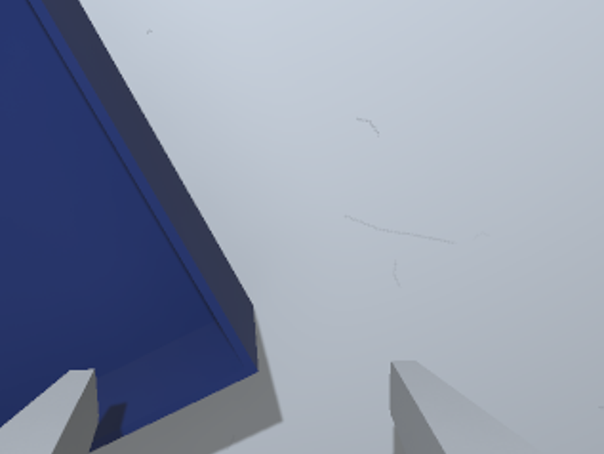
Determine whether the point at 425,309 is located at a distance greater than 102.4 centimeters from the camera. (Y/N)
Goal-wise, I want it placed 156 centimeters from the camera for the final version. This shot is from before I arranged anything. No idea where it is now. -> N
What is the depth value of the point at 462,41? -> 17.4 centimeters or so.
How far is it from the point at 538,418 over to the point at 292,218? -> Close to 11.5 centimeters.
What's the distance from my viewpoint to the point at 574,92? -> Depth: 18.4 centimeters.
